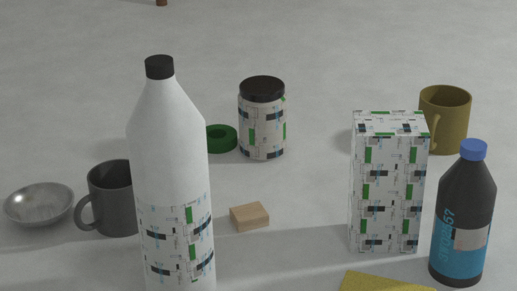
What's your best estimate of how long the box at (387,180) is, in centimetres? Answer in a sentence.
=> The span of the box at (387,180) along its longest direction is 19.1cm.
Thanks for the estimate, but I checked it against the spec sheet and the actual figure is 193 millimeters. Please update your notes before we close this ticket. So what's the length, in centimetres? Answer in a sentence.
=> The longest visible dimension of the box at (387,180) is 19.3cm.
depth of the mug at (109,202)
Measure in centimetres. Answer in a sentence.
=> The mug at (109,202) has a depth from the camera of 98.2cm.
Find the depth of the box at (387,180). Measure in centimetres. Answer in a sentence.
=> Along the camera's viewing axis, the box at (387,180) is 91.1cm out.
